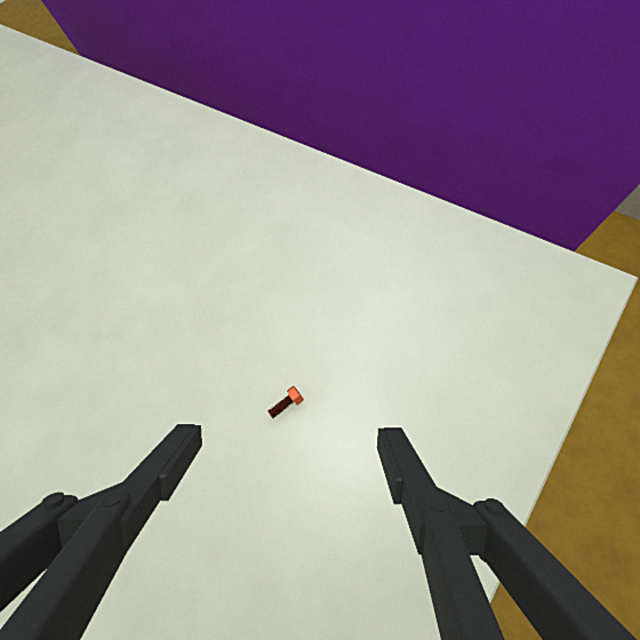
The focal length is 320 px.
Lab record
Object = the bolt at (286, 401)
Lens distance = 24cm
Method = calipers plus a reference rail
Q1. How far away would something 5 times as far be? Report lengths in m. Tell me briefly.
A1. That comes to 1.2 meters.

